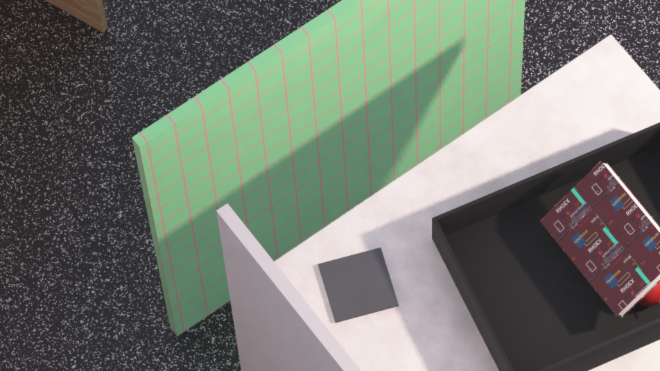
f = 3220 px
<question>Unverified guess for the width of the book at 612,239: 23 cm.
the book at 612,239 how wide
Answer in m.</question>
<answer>0.14</answer>
